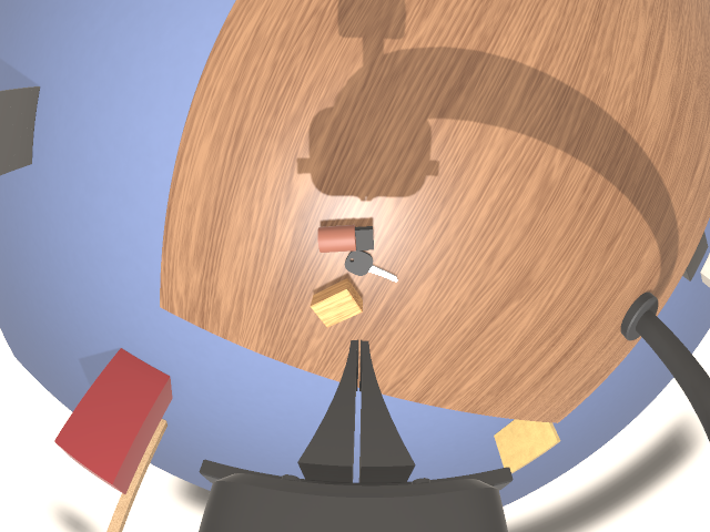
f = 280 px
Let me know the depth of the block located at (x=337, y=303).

0.26m

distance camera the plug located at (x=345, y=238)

0.23m

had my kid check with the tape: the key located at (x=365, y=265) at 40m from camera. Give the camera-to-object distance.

About 0.26m, going by the photo. Is 40m a typo?

